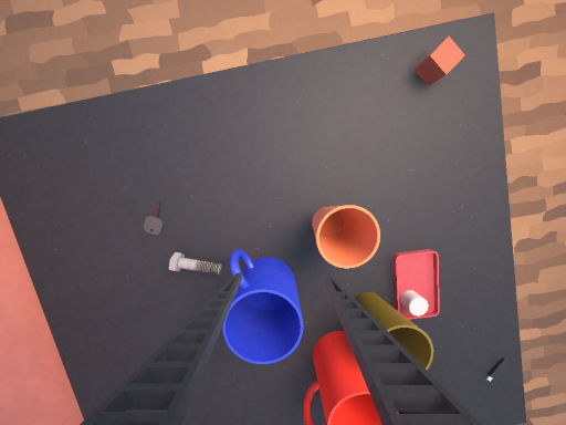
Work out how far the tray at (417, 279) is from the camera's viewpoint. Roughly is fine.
13 in
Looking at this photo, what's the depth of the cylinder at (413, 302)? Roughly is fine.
12 in
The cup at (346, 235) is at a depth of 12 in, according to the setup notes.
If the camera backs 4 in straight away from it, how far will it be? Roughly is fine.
16 in
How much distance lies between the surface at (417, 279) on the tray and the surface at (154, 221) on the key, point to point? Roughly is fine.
16 in
